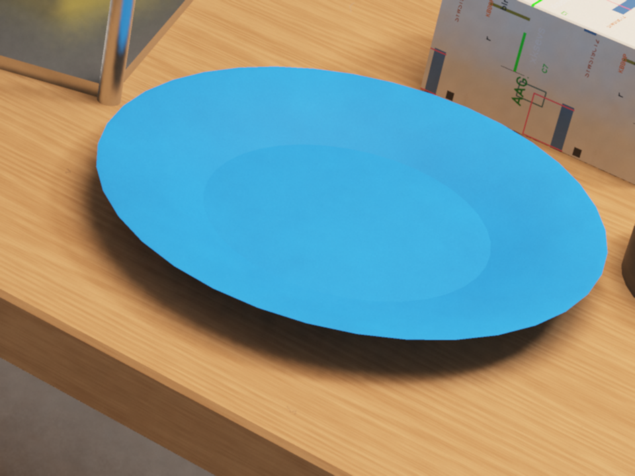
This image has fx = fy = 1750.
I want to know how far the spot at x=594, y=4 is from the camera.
Roughly 82.4 cm.
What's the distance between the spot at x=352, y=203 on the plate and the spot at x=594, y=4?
approx 17.1 cm
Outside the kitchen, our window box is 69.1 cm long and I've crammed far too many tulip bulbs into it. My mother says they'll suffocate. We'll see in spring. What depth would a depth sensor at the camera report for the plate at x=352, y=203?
Its depth is about 74.3 cm.
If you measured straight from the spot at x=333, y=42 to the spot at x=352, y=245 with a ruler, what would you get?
20.1 cm or so.
